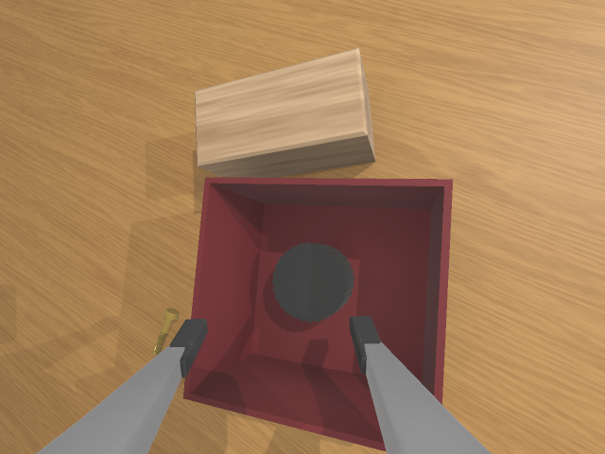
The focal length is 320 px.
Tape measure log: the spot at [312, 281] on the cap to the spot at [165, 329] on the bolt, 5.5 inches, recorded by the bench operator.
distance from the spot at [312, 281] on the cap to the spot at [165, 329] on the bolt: 5.5 inches
